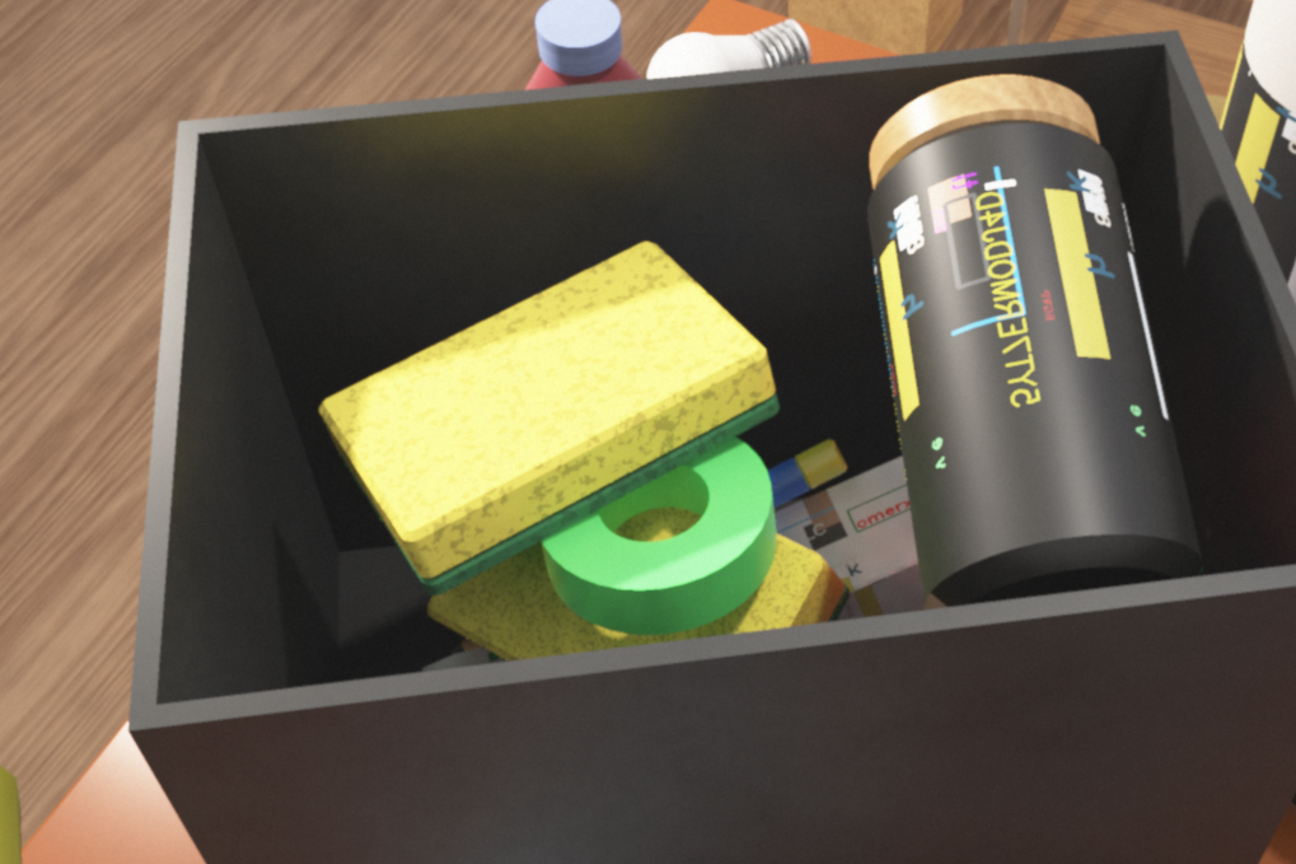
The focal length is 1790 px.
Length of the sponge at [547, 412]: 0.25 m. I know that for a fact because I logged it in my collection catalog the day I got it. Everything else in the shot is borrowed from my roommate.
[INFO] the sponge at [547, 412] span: 0.25 m
